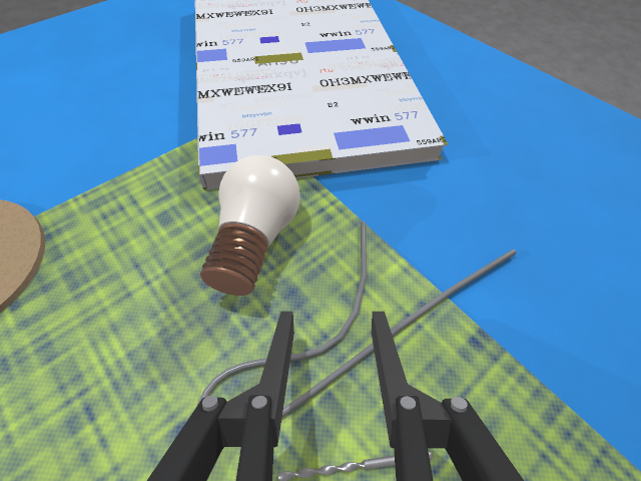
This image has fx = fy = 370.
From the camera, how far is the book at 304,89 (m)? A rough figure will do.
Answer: approximately 0.26 m
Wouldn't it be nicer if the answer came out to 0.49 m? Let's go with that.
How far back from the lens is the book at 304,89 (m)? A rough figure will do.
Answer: approximately 0.26 m
